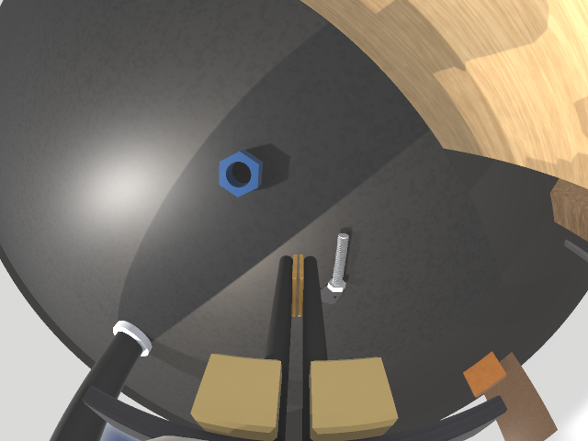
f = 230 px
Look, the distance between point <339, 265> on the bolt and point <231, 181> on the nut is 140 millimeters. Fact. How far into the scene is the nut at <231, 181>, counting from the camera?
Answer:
The camera is 212 millimeters from the nut at <231, 181>.
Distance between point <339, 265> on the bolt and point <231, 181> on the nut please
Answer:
You said it's 140 millimeters.
